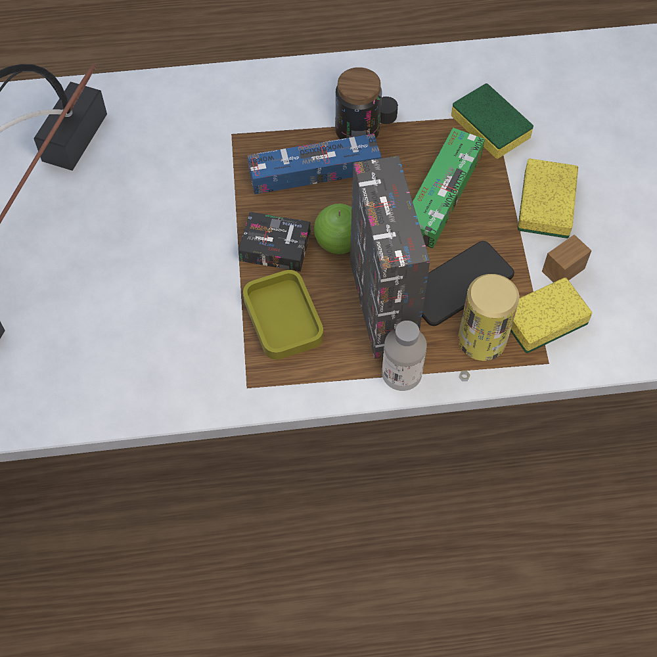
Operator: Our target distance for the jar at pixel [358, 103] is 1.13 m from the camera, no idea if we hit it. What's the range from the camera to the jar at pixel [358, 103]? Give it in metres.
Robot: ~1.56 m
